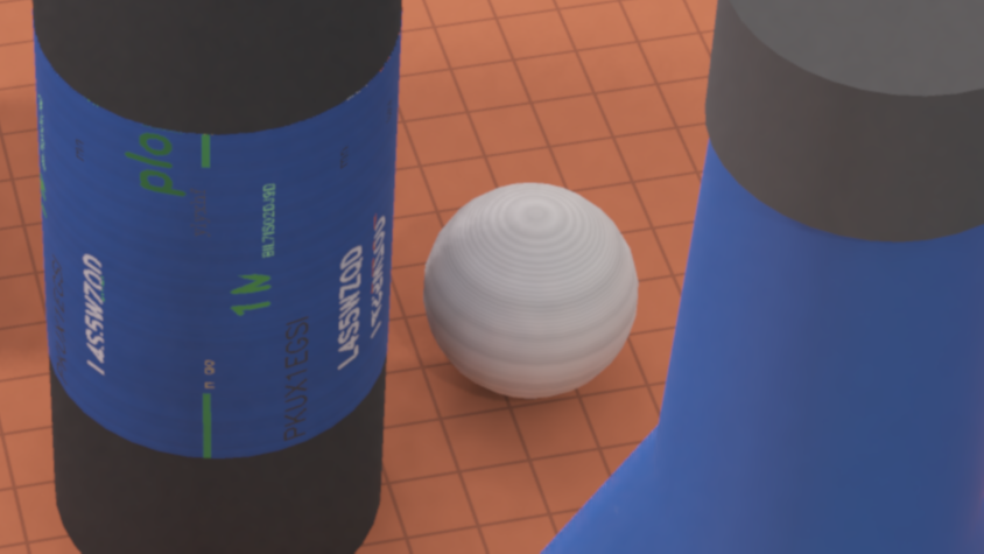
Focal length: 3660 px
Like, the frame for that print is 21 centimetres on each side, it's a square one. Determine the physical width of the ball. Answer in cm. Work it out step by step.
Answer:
Distance from the camera ≈ 67.2 cm
Endpoints: (426, 316), (633, 264)
Size in pixels = √((633 − 426)² + (316 − 264)²) = 213 px
Physical size = distance from the camera × size in pixels / focal length = 67.2 × 213 / 3660 = 3.9 cm
